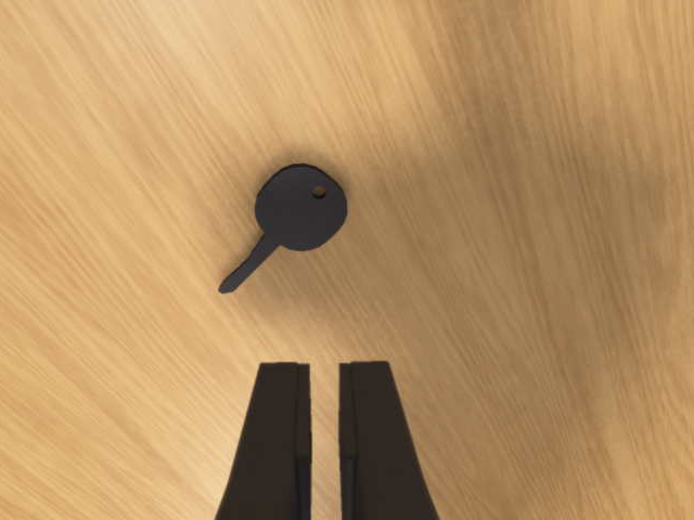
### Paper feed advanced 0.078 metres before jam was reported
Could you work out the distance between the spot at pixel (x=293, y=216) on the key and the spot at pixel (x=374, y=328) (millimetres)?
53

